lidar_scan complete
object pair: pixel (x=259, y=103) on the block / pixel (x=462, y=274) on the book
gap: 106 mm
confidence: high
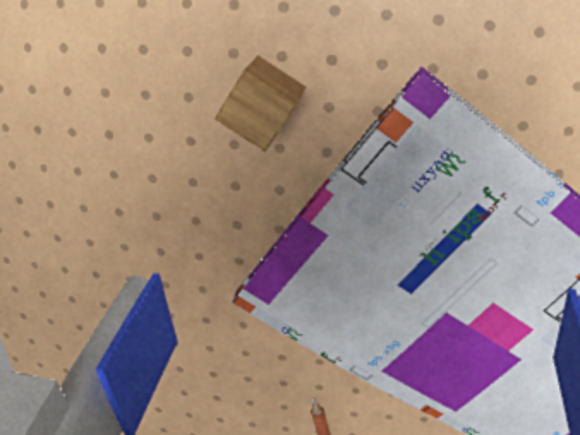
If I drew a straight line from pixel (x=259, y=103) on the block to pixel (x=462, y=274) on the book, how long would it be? 106 mm.
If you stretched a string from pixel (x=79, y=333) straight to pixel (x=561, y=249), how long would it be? Approximately 240 mm.
